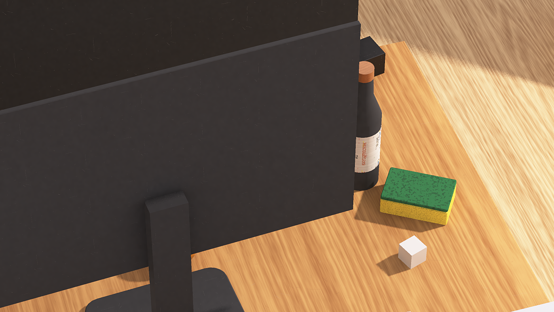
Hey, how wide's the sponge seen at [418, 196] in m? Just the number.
0.08

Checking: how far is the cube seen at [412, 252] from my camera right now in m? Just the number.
2.8

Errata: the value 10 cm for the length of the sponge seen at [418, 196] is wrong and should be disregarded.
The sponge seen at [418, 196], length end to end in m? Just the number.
0.11

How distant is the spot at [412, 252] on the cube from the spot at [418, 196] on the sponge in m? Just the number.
0.11

